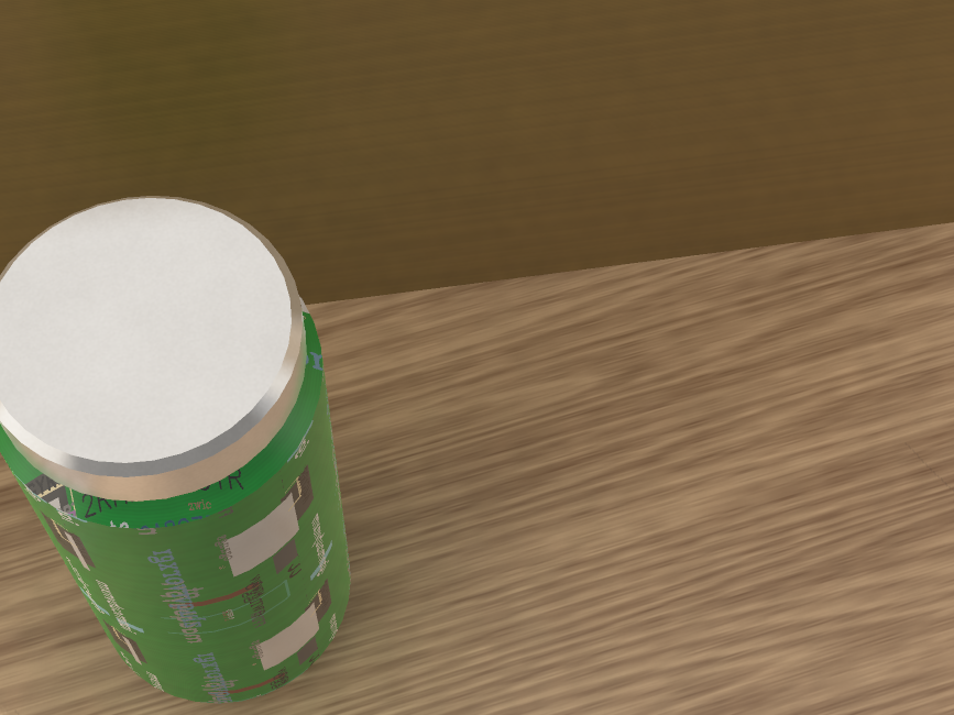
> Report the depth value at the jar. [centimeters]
around 28.1 cm
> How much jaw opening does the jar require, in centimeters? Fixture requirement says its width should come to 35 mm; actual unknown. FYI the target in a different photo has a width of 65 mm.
around 6.4 cm
